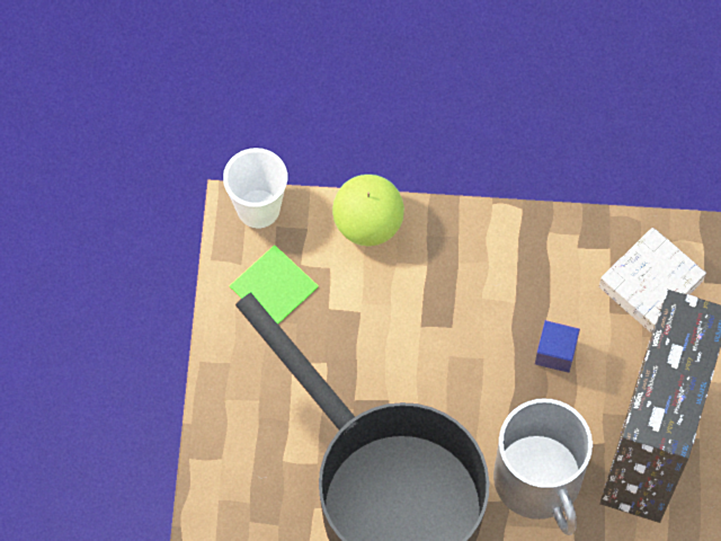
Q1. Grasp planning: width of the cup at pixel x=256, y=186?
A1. 0.06 meters

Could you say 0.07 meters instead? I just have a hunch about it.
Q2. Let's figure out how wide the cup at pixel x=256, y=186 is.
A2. 0.06 meters

